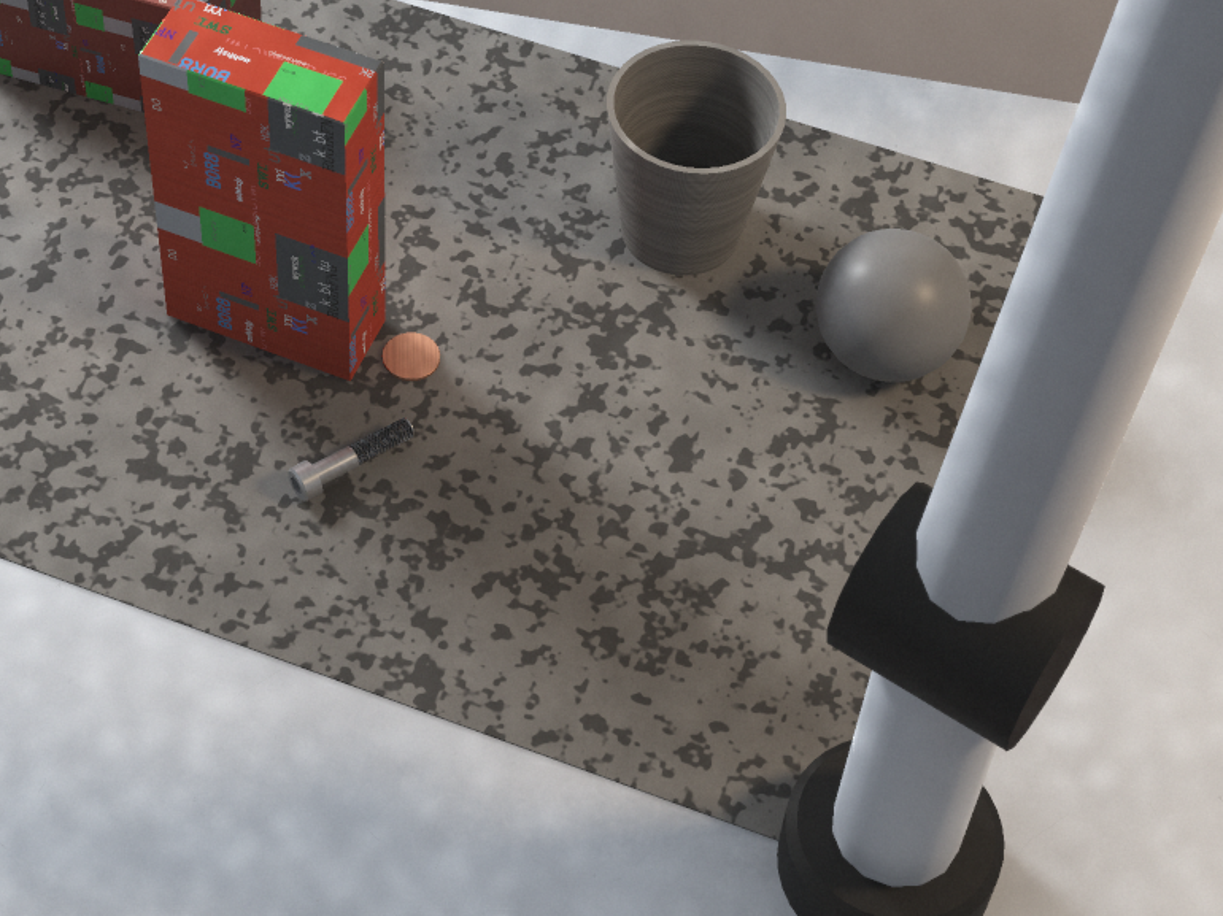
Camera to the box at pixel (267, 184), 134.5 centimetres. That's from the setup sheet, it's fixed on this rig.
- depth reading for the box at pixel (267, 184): 134.5 centimetres
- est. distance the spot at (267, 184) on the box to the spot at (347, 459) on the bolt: 15.8 centimetres
